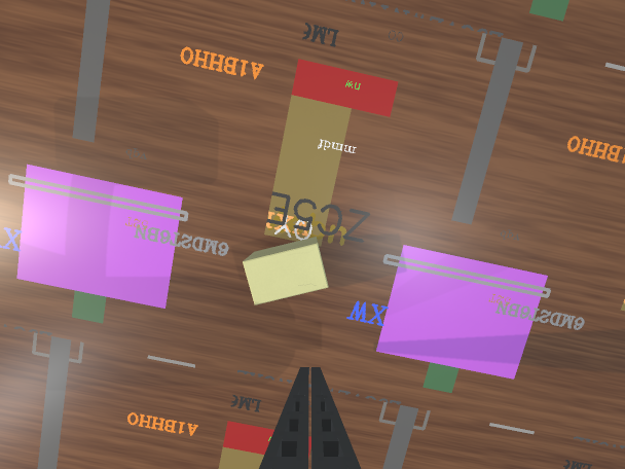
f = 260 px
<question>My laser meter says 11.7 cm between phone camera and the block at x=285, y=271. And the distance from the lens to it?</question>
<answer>11.7 cm.</answer>
